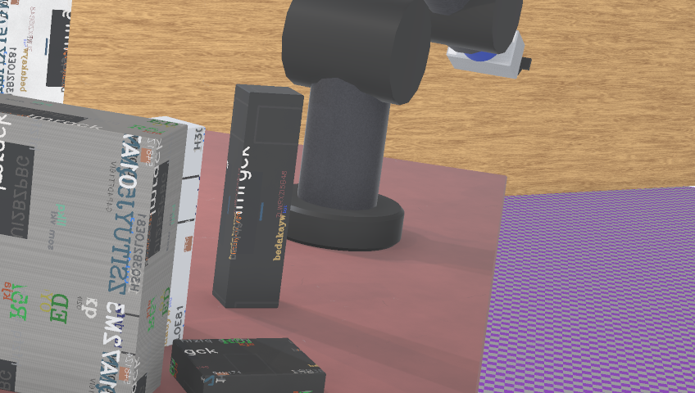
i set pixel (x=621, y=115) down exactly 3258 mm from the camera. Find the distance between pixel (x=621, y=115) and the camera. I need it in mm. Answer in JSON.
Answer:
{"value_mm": 3258}
